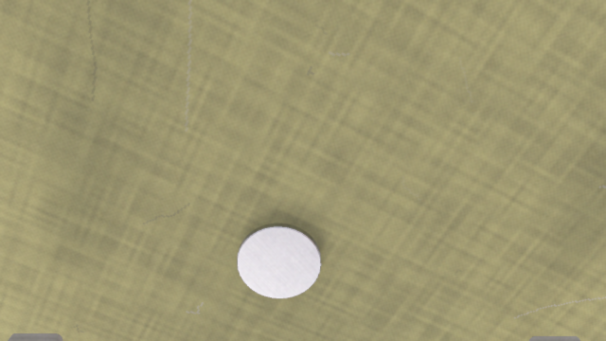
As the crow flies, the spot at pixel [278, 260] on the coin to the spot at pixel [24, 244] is 55 mm.
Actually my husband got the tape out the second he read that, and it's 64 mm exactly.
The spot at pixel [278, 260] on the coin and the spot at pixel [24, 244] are 64 mm apart.
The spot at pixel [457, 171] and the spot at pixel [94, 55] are 85 mm apart.
